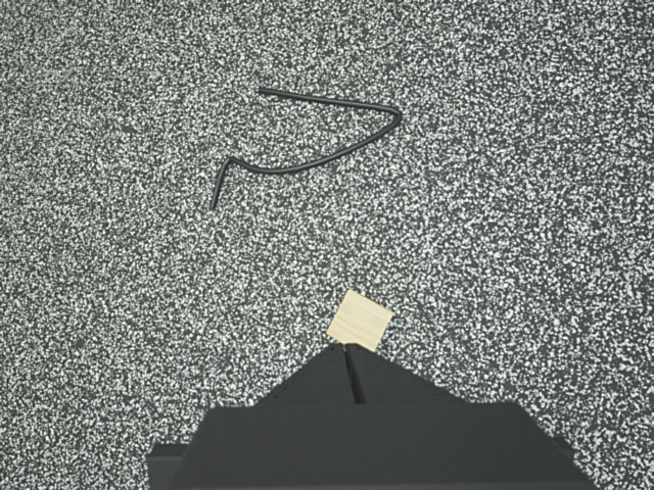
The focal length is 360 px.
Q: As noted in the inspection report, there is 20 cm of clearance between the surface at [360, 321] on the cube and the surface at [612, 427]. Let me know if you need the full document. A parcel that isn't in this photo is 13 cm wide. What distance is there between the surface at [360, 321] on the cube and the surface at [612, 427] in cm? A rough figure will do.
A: 20 cm
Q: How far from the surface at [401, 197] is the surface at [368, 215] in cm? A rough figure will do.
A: 3 cm
